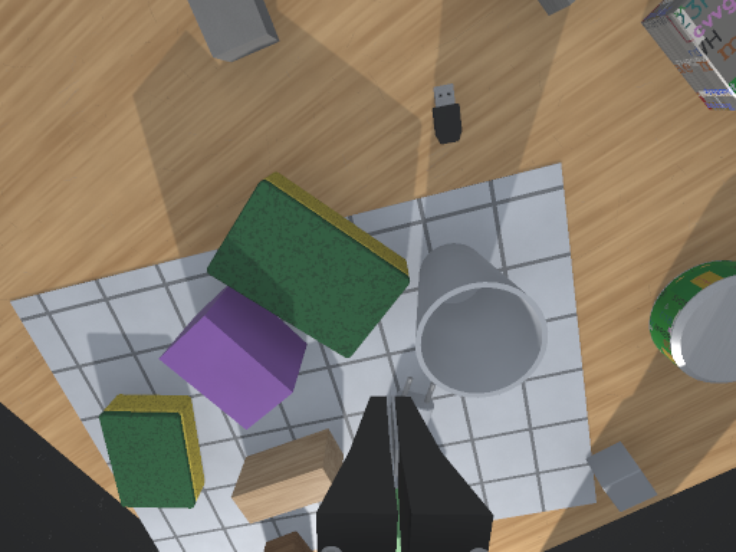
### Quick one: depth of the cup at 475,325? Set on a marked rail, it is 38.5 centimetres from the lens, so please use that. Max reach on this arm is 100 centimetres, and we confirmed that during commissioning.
38.5 centimetres.

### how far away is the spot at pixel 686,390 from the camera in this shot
About 46.1 centimetres.

